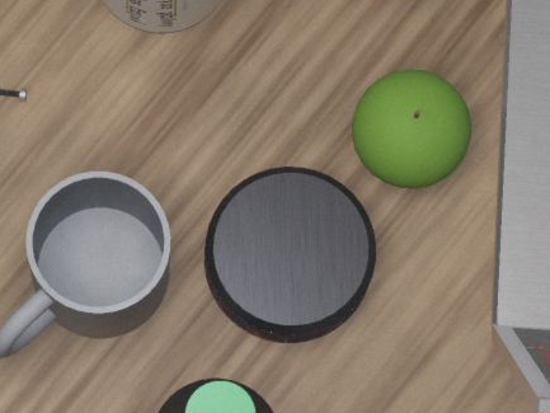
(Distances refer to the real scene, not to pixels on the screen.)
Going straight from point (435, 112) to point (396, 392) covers 0.14 meters.
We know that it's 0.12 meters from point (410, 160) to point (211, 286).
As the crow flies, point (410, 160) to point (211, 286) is 0.12 meters.
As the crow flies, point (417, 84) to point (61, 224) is 0.2 meters.
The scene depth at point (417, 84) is 1.56 meters.
